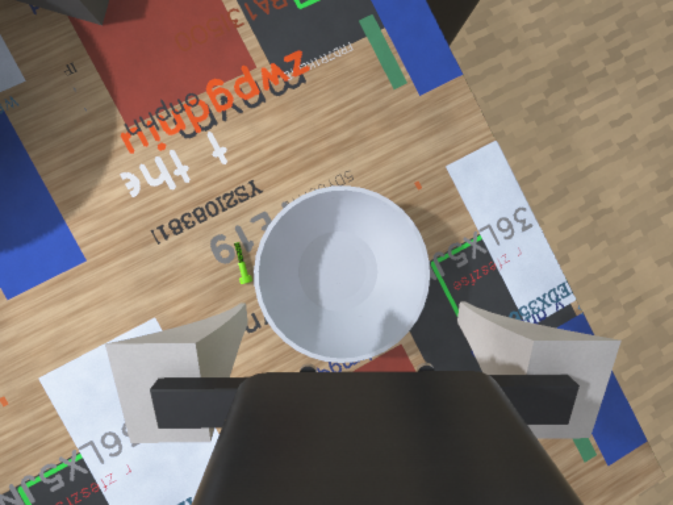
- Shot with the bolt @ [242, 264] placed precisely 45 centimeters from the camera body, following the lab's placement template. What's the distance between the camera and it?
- It's 45 centimeters.
